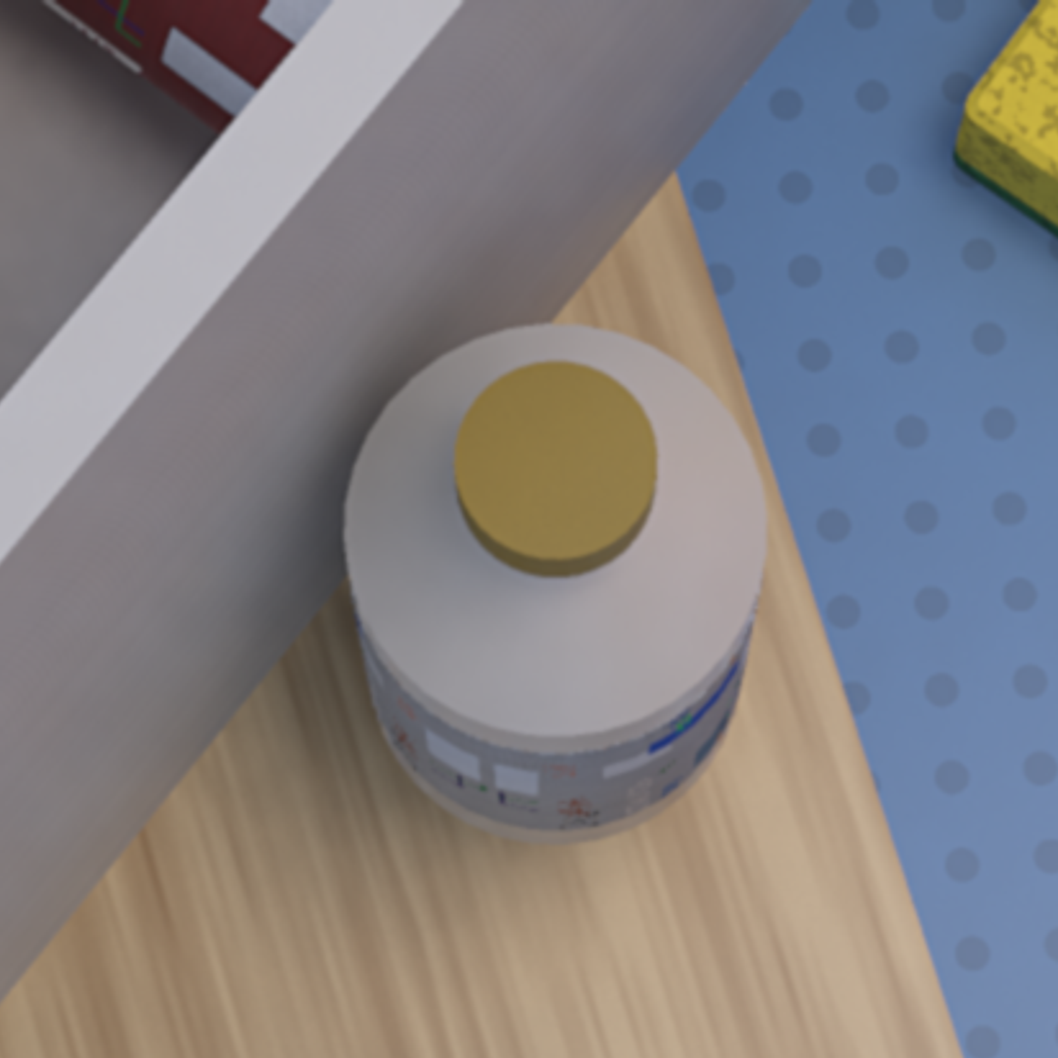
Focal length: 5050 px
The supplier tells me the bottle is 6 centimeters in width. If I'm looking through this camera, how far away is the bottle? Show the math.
True size ≈ 6.0 cm, as given
Edges: (353, 584), (758, 584)
Size in pixels = 758 - 353 = 405 px
Depth = focal length · true size / size in pixels = 5050 · 6.0 / 405 = 74.8 cm
